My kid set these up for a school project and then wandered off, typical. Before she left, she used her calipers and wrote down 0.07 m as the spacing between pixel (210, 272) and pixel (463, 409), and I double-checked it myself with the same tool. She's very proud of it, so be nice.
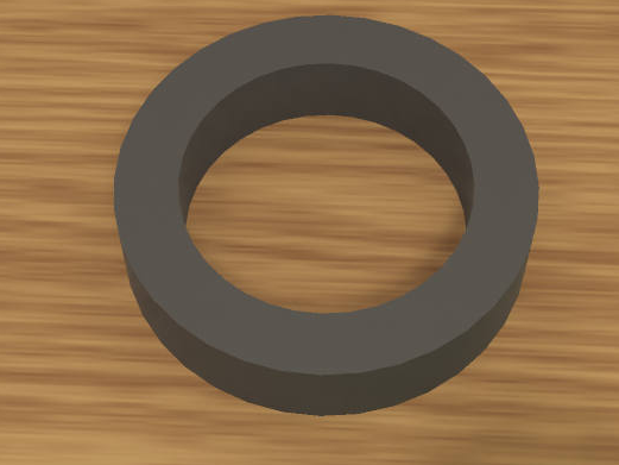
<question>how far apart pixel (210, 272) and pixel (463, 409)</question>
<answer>0.07 m</answer>
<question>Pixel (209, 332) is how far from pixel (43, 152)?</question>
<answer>0.08 m</answer>
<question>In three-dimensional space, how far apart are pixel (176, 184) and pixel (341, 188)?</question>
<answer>0.05 m</answer>
